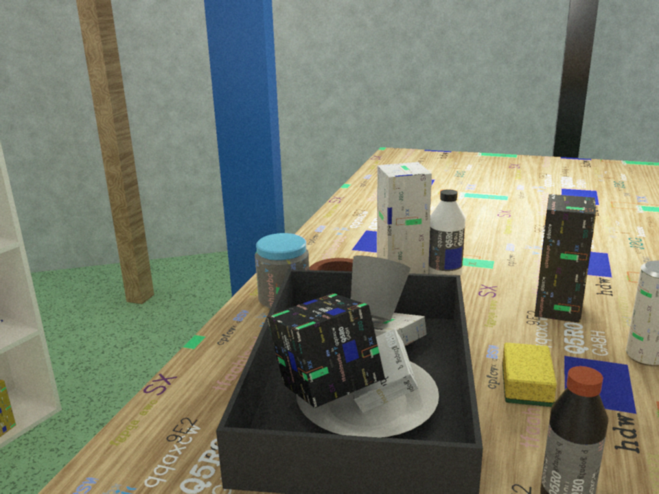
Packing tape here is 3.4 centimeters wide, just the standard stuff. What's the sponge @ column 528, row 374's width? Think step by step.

Distance from the camera ≈ 78.3 cm
Edge pixels: (502, 372), (554, 376)
Size in pixels = √((554 - 502)² + (376 - 372)²) = 52 px
Focal length ≈ 640 px
Real size = distance from the camera · size in pixels / focal length = 78.3 · 52 / 640 = 6.4 cm
